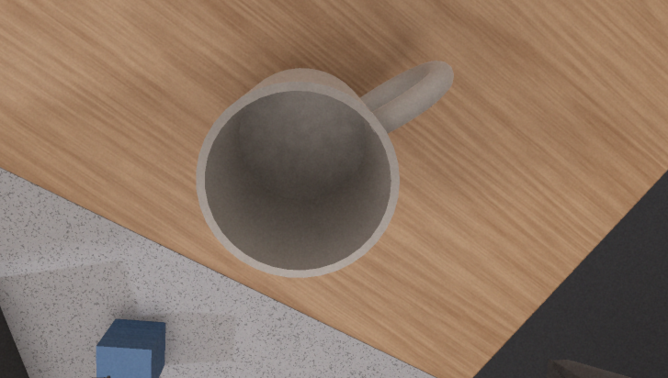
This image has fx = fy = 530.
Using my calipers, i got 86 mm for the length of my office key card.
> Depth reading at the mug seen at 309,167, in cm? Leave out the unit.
27.4
